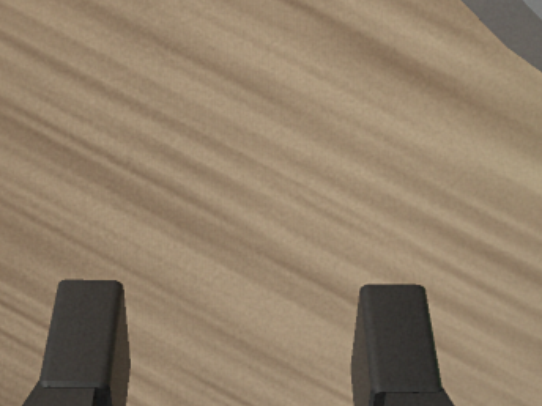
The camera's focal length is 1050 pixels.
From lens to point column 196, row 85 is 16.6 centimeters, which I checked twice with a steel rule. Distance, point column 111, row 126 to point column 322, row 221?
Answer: About 3.8 centimeters
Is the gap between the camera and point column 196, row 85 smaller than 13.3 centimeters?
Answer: No
